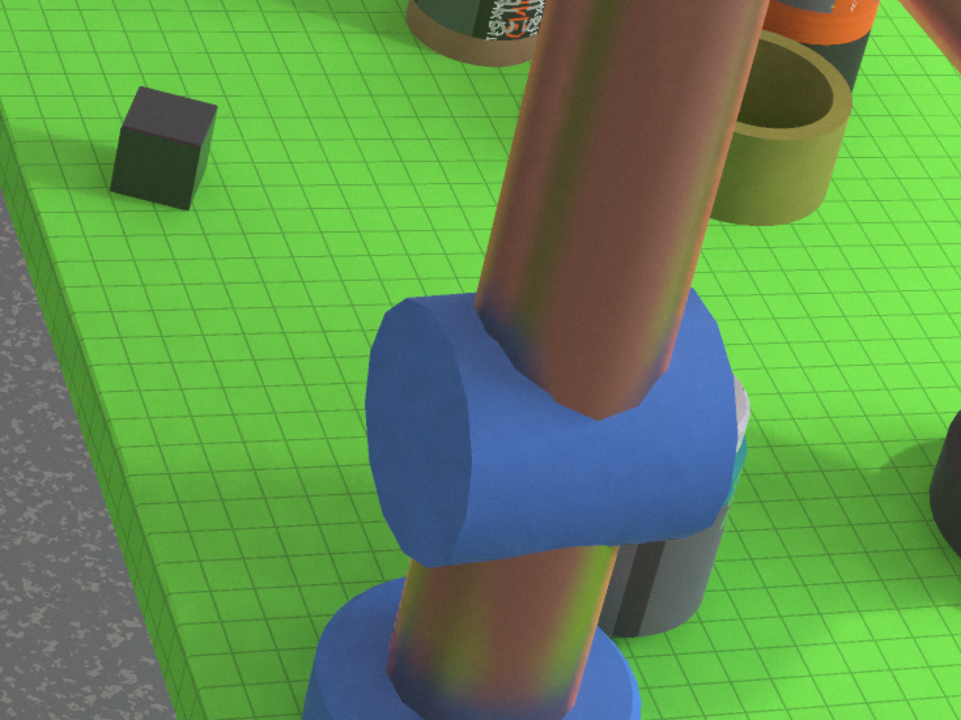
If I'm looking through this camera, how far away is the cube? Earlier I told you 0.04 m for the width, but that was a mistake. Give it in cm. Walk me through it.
Physical size: about 3.8 cm
Opposite edges: (120, 137), (207, 159)
Apparent size = sqrt((207 - 120)^2 + (159 - 137)^2) = 90 px
Focal length: about 3780 px
Depth = focal length * physical size / apparent size = 3780 * 3.8 / 90 = 159.6 cm
